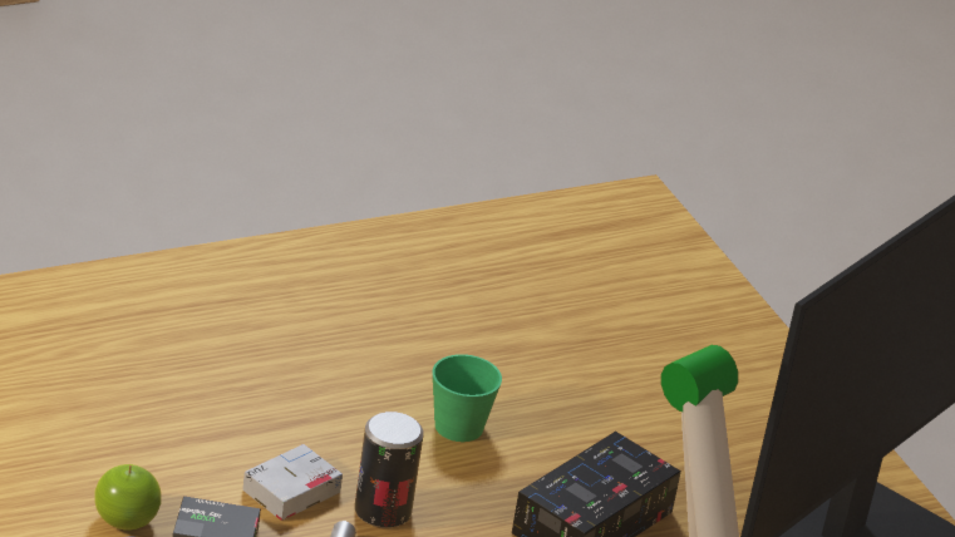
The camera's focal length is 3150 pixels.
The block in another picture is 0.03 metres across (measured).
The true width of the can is 0.06 metres.
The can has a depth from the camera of 3.52 metres.
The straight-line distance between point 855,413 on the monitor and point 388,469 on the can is 0.52 metres.
